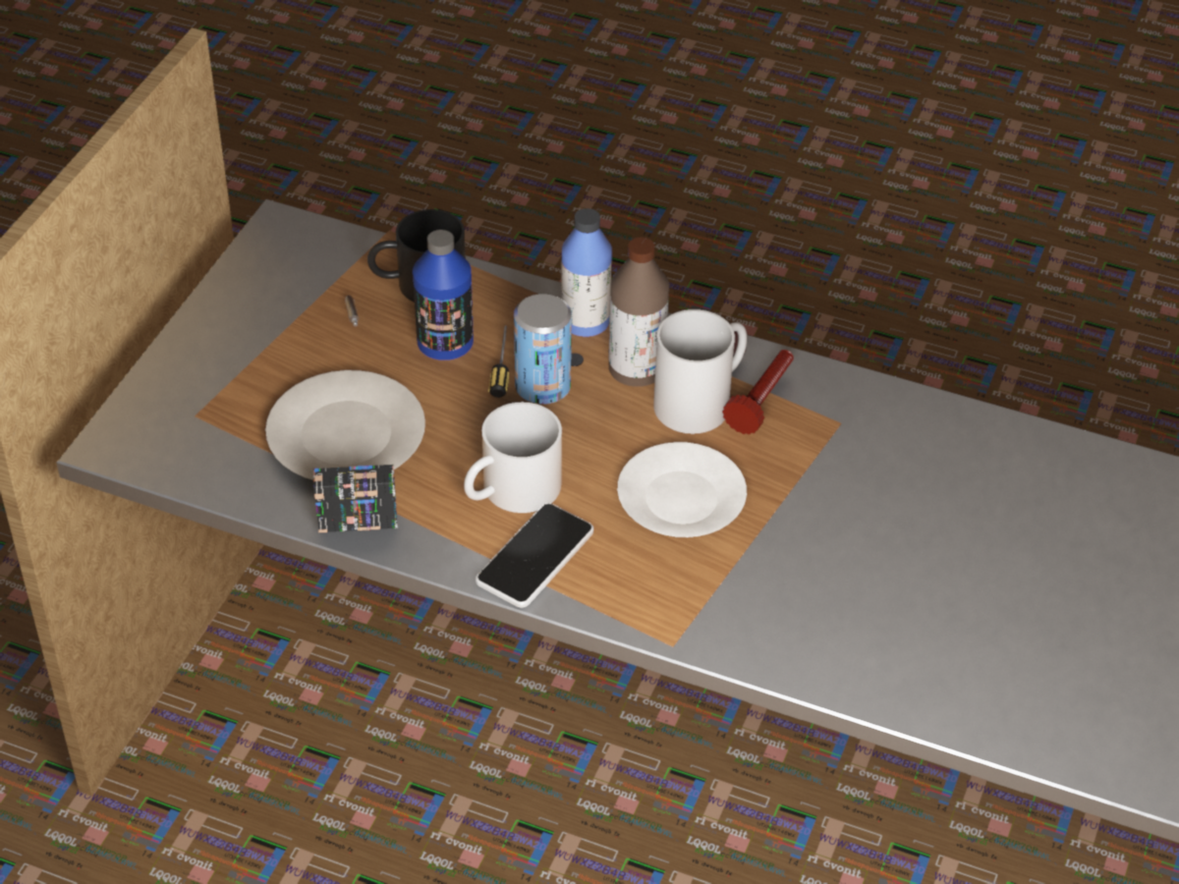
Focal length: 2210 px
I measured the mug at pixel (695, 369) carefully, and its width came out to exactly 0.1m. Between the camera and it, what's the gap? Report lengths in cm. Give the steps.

True span ≈ 10.0 cm, as given
Edges: (657, 360), (730, 382)
Span in the image = √((730 − 657)² + (382 − 360)²) = 76 px
Distance = focal length × true span ÷ span in the image = 2210 × 10.0 ÷ 76 = 290.8 cm
